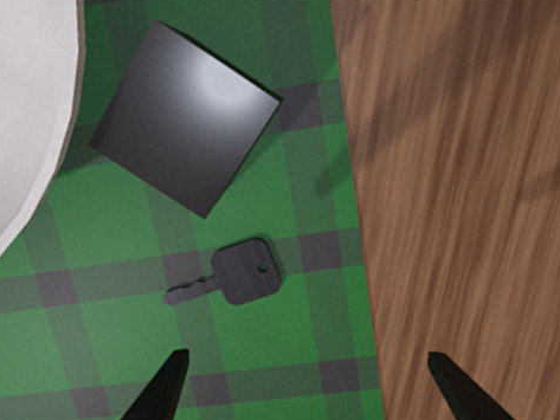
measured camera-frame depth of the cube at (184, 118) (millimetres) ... 135
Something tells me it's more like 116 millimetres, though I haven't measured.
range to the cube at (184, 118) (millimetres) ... 135
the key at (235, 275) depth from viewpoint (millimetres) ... 183
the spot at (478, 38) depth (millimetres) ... 166
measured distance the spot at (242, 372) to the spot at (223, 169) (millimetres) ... 95
